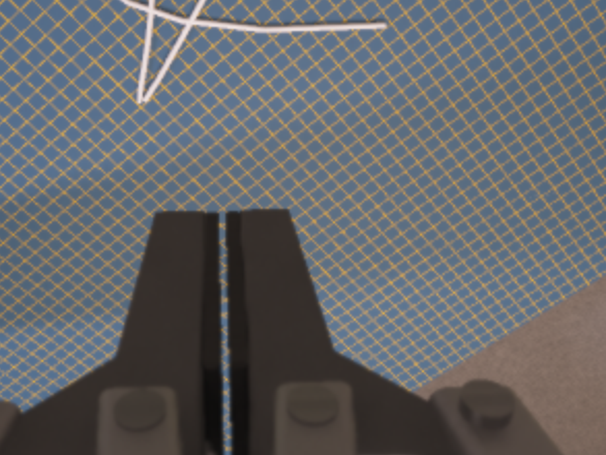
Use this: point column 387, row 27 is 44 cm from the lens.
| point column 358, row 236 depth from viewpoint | 51.8 cm. |
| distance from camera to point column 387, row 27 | 44 cm. |
